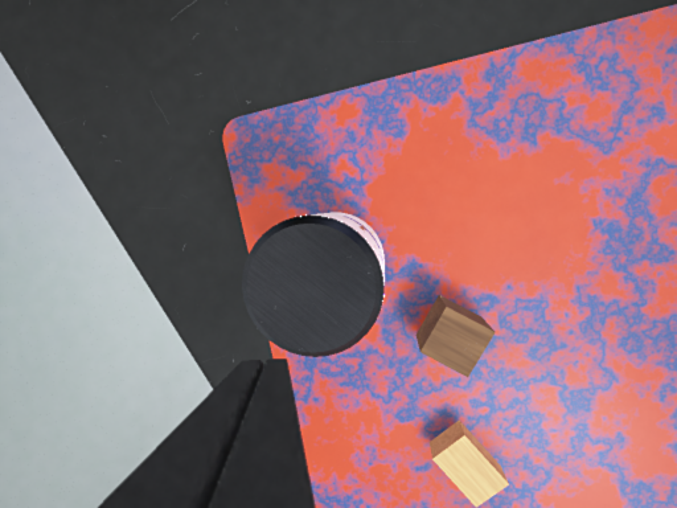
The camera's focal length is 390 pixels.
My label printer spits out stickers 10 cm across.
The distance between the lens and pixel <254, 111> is 30 cm.
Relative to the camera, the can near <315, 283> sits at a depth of 19 cm.
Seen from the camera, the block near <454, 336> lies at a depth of 26 cm.
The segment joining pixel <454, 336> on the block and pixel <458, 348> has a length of 1 cm.
